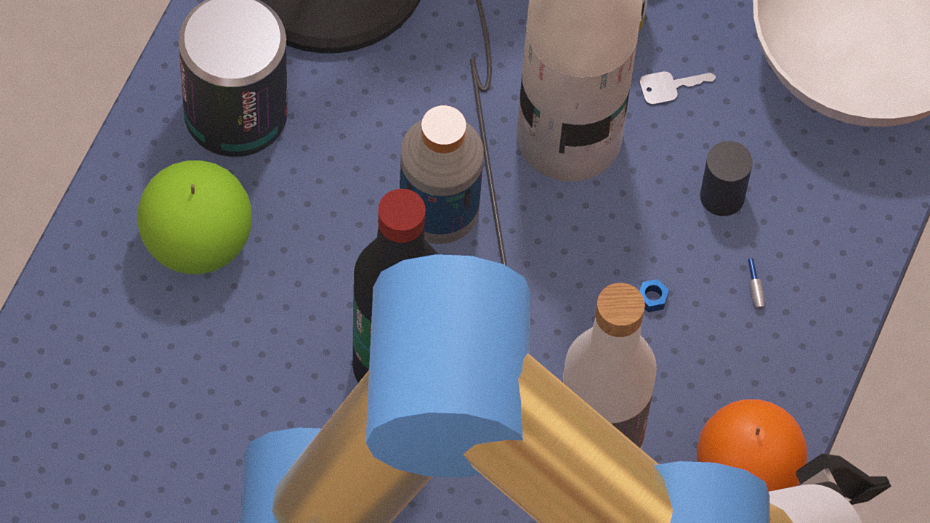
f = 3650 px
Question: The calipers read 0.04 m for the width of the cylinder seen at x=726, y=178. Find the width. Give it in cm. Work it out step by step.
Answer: Real size: about 4.0 cm (as stated)
So the width is 4.0 cm.
